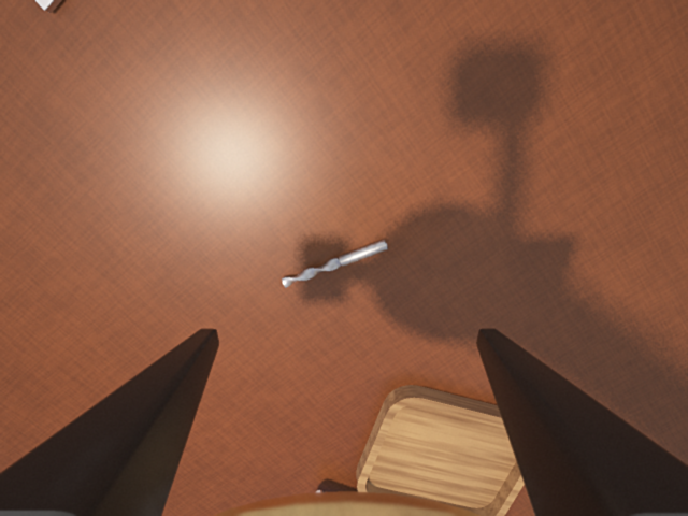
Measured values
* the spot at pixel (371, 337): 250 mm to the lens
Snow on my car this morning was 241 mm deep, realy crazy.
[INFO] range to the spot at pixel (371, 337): 250 mm
